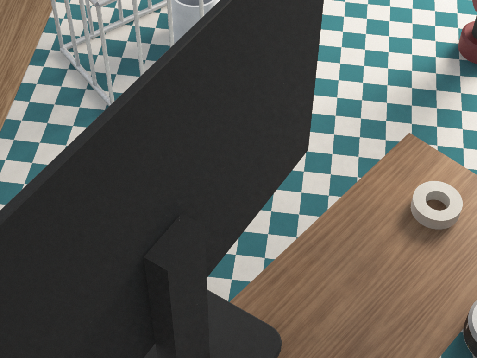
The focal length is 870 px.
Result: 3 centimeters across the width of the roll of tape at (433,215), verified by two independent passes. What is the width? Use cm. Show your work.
Actual size = 3.0 cm (from the question)
There's nothing to calculate: the width is 3.0 cm.
